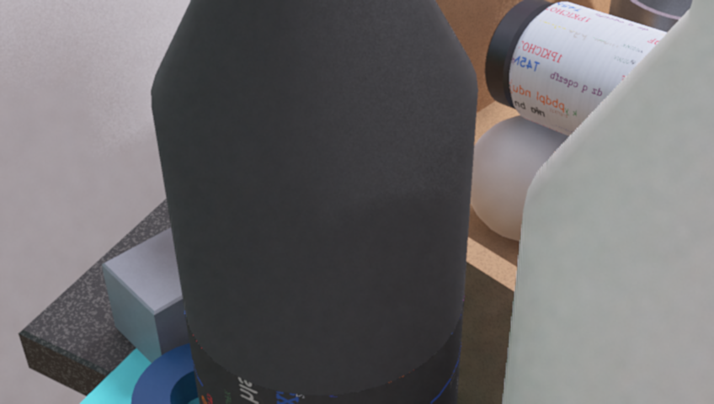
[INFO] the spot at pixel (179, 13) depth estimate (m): 1.04
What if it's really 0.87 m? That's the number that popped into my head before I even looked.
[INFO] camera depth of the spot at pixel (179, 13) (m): 1.04
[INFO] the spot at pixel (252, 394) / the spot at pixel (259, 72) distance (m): 0.106
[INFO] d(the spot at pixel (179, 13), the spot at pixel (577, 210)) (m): 0.853
